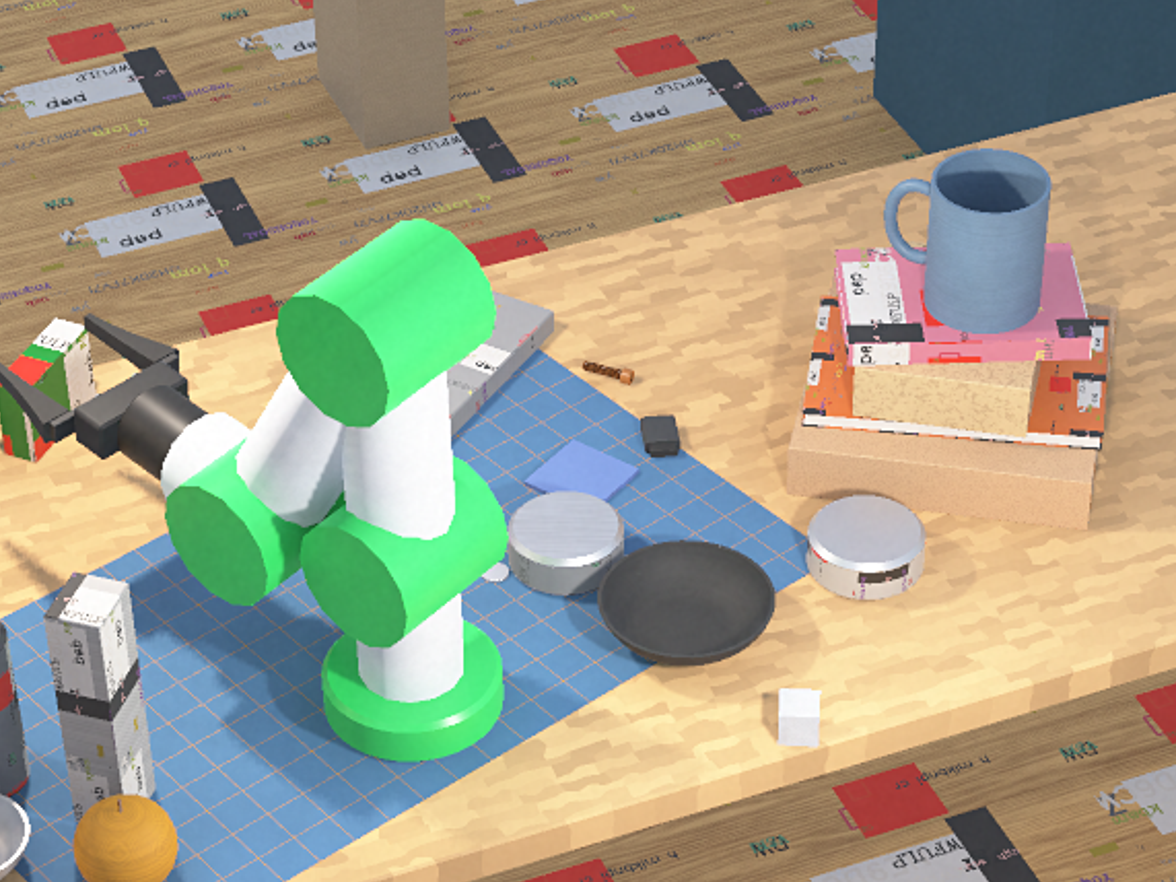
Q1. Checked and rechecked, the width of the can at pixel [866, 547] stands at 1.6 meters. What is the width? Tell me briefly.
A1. It looks closer to 0.08 meters, so I'd double-check that 1.6 meters.

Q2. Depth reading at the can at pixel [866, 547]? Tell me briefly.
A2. Roughly 2.36 meters from the viewpoint.

